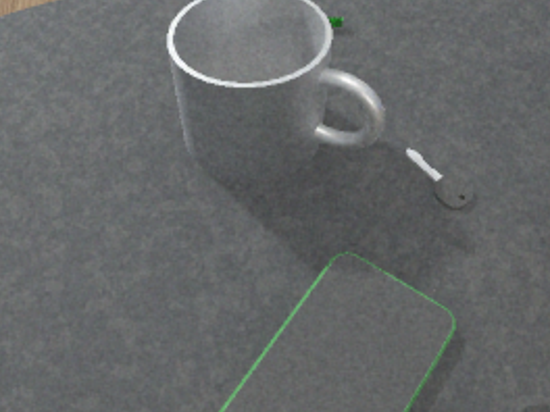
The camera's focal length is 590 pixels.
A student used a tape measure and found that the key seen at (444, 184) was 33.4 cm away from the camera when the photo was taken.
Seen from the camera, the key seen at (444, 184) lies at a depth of 33.4 cm.
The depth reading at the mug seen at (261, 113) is 28.9 cm.
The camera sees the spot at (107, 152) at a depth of 35.2 cm.
